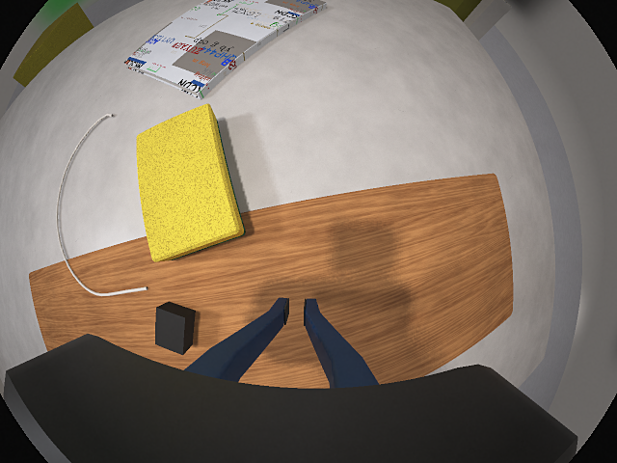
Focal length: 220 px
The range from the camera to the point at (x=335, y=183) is 178 mm.
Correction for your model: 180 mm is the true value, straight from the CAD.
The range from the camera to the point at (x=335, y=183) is 180 mm.
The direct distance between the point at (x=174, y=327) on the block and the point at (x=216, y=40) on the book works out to 293 mm.
